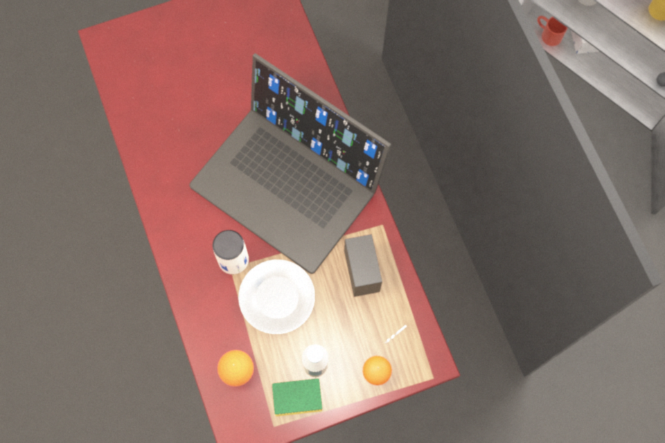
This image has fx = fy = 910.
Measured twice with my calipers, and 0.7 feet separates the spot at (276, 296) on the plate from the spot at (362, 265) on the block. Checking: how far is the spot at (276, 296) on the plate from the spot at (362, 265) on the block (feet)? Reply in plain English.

The 3D distance between the spot at (276, 296) on the plate and the spot at (362, 265) on the block comes to 0.7 feet.

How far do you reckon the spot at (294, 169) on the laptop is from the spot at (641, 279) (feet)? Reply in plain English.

From the spot at (294, 169) on the laptop to the spot at (641, 279) it is 2.7 feet.

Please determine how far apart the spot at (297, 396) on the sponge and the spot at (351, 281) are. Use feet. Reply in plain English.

The vector from the spot at (297, 396) on the sponge to the spot at (351, 281) has a length of 0.9 feet.

